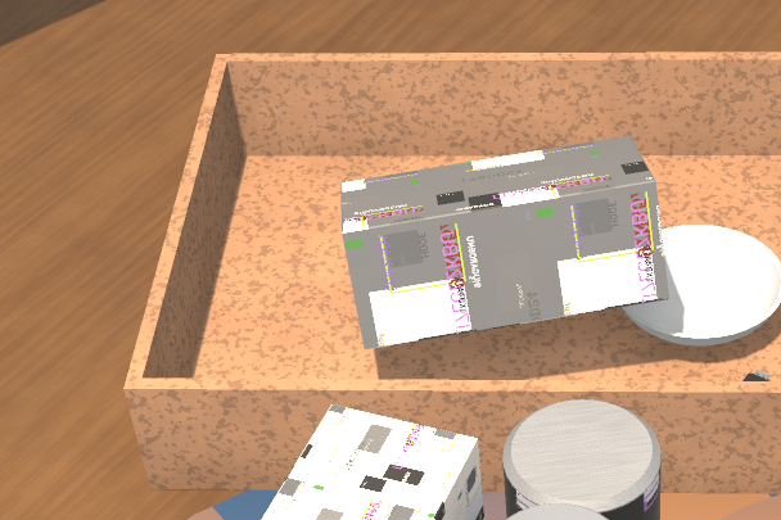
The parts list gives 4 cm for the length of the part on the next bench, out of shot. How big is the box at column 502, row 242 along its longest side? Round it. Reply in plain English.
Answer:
The overall length of the box at column 502, row 242 works out to 17 cm.
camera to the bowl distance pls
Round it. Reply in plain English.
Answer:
Seen from the camera, the bowl lies at a depth of 110 cm.
